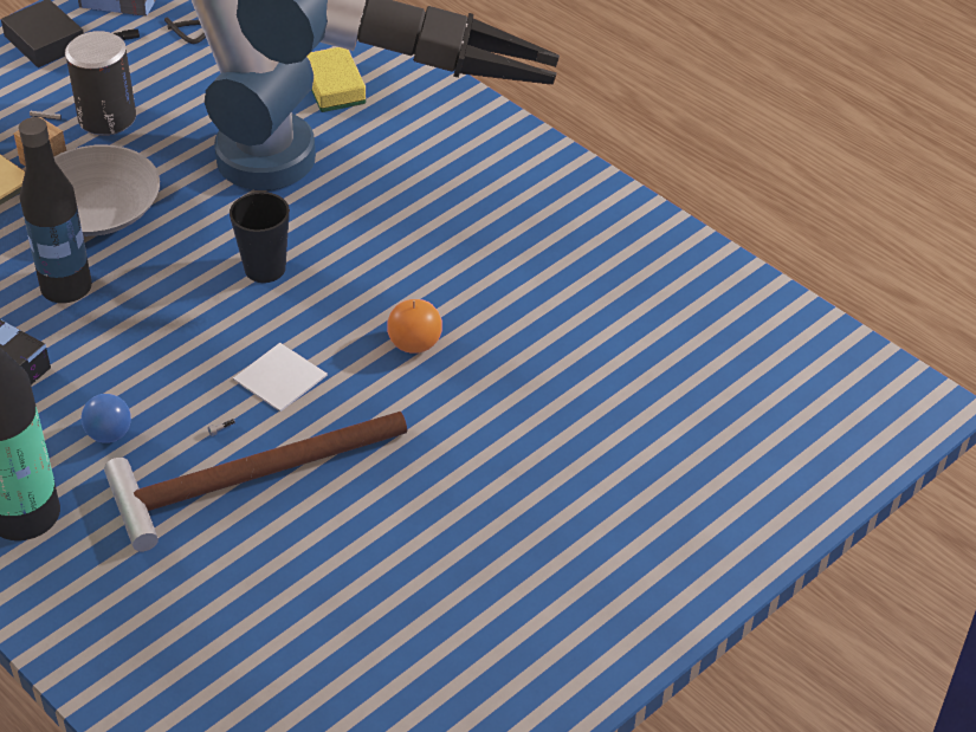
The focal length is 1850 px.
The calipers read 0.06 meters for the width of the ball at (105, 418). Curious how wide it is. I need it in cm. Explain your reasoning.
Physical span = 6.0 cm (your figure)
So the width is 6.0 cm.
